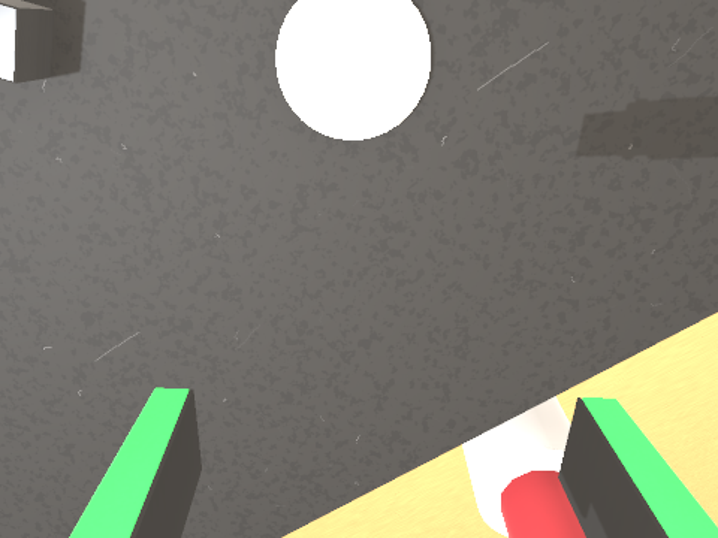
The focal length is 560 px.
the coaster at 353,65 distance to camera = 31.1 centimetres
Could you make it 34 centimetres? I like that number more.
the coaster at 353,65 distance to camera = 31.1 centimetres
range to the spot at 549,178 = 34.2 centimetres
